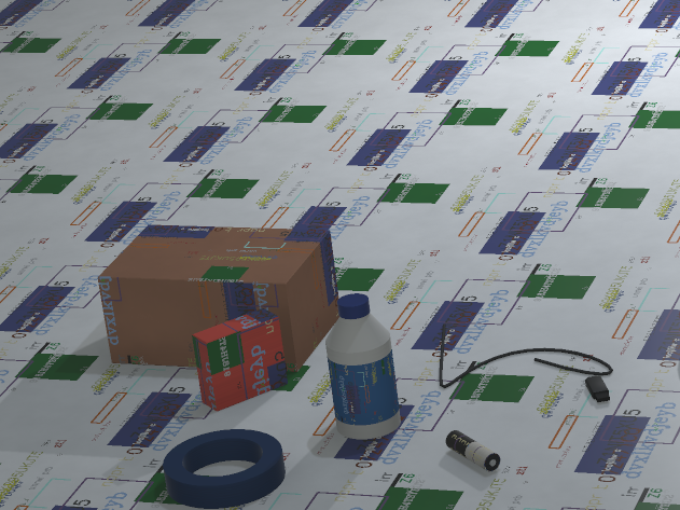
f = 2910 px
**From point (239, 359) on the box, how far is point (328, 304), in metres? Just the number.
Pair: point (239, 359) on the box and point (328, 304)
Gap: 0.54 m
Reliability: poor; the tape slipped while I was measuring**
0.17

